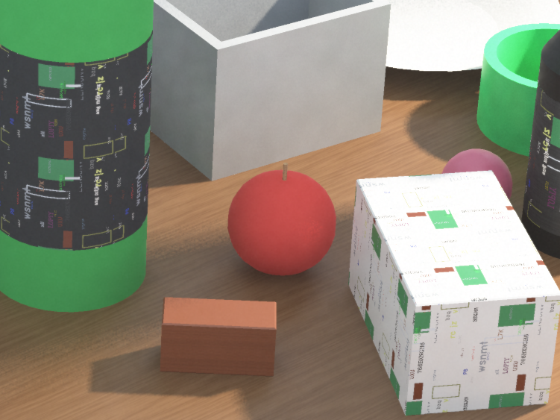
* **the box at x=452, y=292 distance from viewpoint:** 1.3m.
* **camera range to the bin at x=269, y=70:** 1.5m.
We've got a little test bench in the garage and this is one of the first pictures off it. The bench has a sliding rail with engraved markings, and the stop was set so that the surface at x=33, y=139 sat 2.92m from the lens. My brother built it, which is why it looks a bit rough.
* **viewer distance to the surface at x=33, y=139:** 2.92m.
